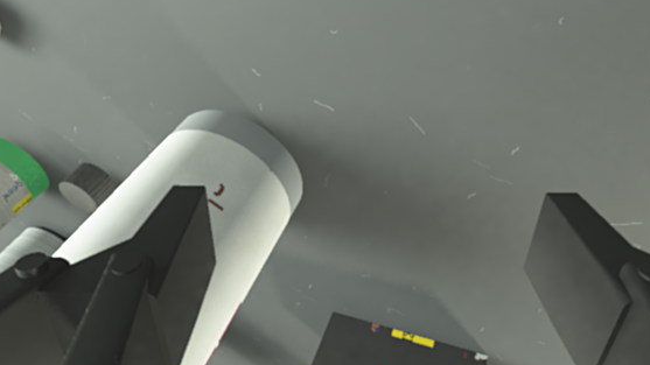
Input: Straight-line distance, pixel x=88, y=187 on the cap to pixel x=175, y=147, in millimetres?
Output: 113 mm
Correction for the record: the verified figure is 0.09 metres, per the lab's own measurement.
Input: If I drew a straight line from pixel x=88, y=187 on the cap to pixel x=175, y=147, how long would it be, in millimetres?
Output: 90 mm
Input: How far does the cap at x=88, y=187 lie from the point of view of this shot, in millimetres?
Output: 217 mm
